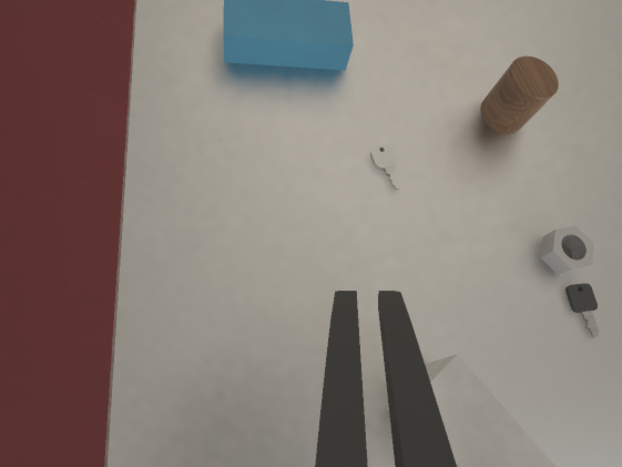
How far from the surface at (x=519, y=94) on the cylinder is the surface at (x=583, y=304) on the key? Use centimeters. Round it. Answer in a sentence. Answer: The straight-line distance between the surface at (x=583, y=304) on the key and the surface at (x=519, y=94) on the cylinder is 17 centimetres.
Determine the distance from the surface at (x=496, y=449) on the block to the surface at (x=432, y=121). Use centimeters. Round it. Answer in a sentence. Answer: Going straight from the surface at (x=496, y=449) on the block to the surface at (x=432, y=121) covers 25 centimetres.
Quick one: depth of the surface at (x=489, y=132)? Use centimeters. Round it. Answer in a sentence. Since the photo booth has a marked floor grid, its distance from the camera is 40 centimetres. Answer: The depth of the surface at (x=489, y=132) is 40 centimetres.
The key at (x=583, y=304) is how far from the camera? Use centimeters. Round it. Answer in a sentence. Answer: The range from the camera to the key at (x=583, y=304) is 35 centimetres.
